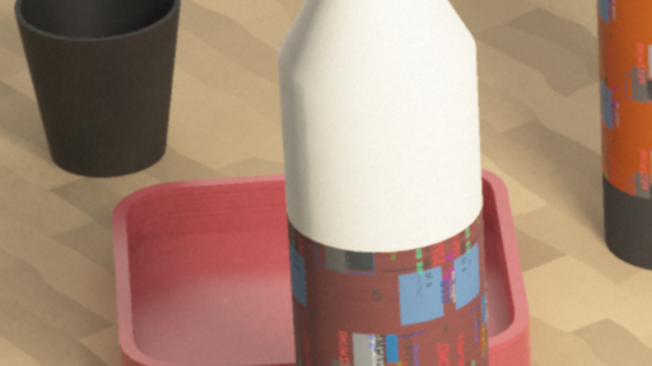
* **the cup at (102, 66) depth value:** 3.14 meters
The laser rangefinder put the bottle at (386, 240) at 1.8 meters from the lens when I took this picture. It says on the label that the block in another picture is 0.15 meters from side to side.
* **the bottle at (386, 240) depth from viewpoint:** 1.8 meters
